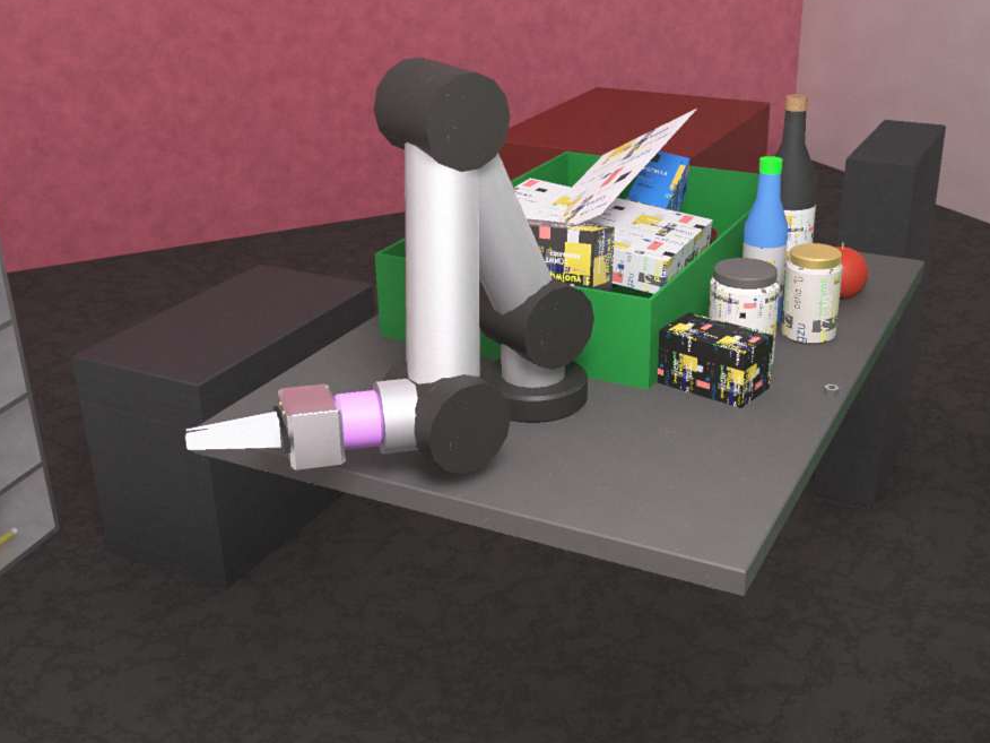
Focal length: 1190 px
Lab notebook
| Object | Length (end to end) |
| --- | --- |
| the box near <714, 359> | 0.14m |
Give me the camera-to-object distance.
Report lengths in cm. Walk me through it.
Real span ≈ 14.0 cm, as given
Opposite edges: (659, 345), (770, 374)
Apparent span = √((770 - 659)² + (374 - 345)²) = 115 px
Distance from the camera = focal length × real span / apparent span = 1190 × 14.0 / 115 = 144.9 cm
